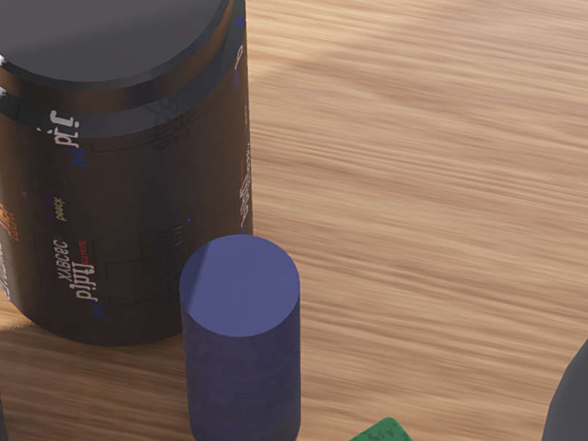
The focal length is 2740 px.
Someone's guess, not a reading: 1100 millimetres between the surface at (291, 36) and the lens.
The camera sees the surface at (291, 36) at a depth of 974 millimetres.
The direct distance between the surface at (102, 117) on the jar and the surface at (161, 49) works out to 27 millimetres.
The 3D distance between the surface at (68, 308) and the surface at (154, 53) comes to 124 millimetres.
